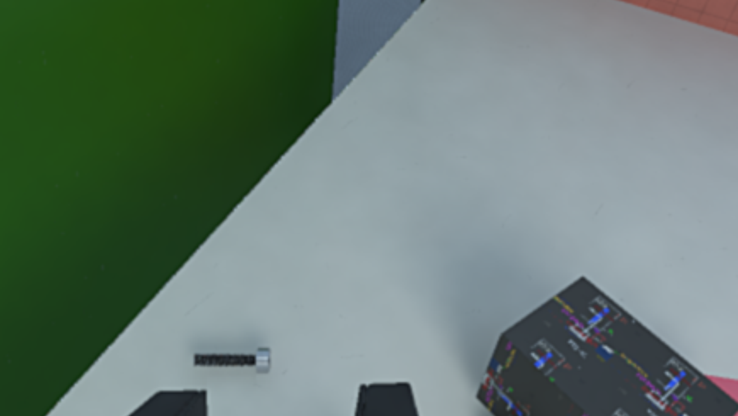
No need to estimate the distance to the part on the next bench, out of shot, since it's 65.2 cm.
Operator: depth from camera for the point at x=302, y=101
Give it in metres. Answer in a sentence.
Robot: The range from the camera to the point at x=302, y=101 is 1.329 m.
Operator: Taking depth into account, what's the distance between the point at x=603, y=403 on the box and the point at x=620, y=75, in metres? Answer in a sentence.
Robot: A straight line from the point at x=603, y=403 on the box to the point at x=620, y=75 would be 0.607 m long.
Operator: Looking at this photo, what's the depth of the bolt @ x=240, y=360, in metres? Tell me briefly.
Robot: The bolt @ x=240, y=360 sits 0.495 m from the camera.
